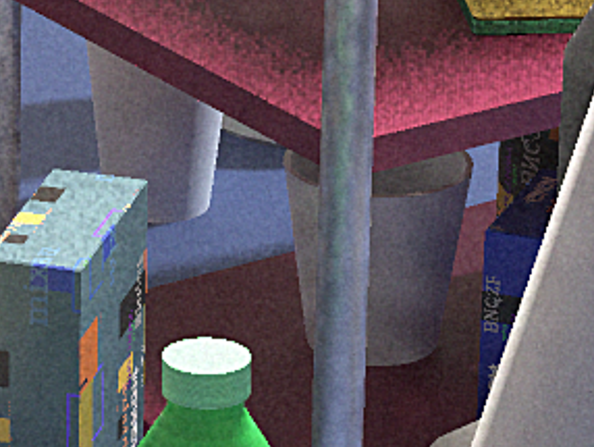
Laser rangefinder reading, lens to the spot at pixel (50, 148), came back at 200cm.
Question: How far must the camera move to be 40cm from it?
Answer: 160cm

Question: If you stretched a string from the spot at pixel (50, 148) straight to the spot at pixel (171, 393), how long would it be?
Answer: 54cm

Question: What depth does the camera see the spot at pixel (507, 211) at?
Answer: 175cm

